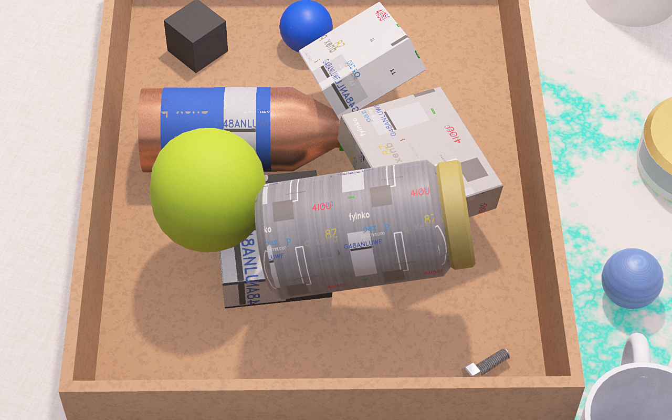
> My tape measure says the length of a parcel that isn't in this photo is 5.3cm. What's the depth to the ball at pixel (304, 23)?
100.1cm
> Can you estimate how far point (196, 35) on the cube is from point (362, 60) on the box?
14.7cm
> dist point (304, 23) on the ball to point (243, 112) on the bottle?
11.5cm
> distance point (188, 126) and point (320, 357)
18.1cm
